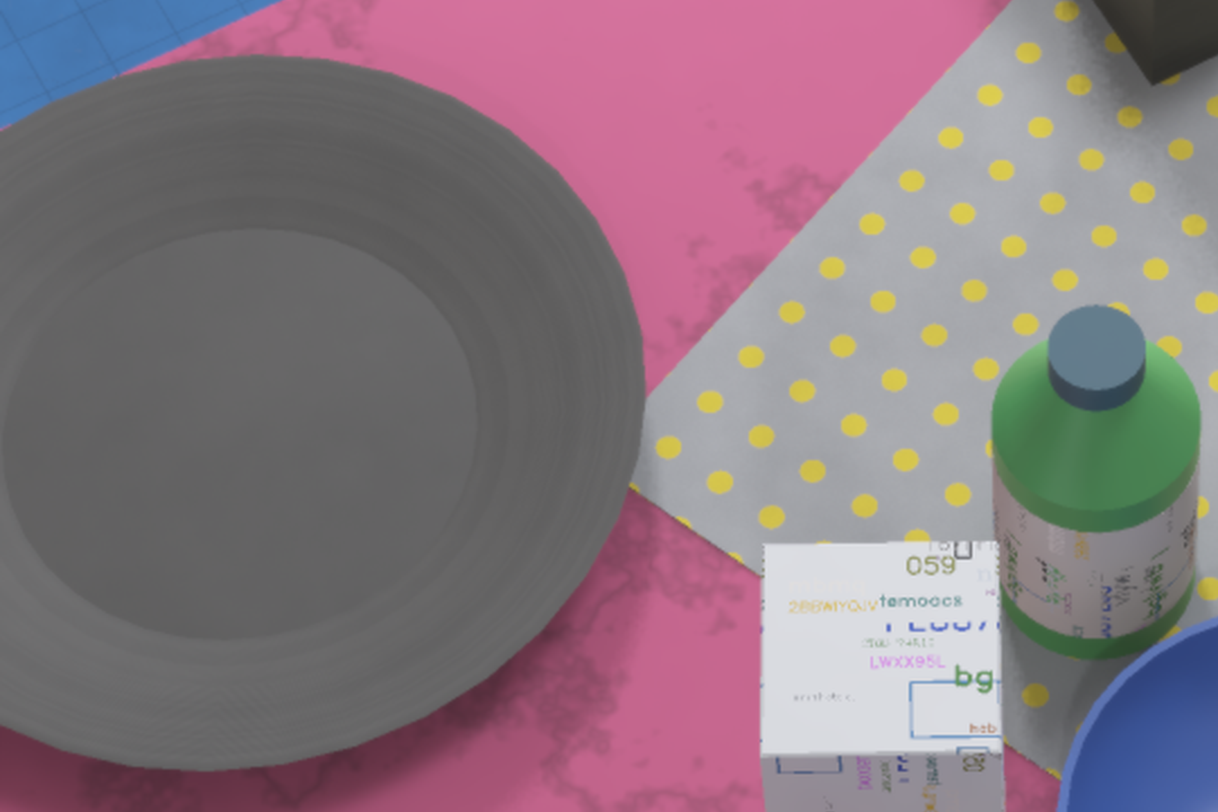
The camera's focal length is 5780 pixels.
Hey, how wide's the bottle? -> 6 centimeters
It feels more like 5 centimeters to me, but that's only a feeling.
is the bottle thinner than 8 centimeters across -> Yes
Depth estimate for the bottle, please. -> 177 centimeters
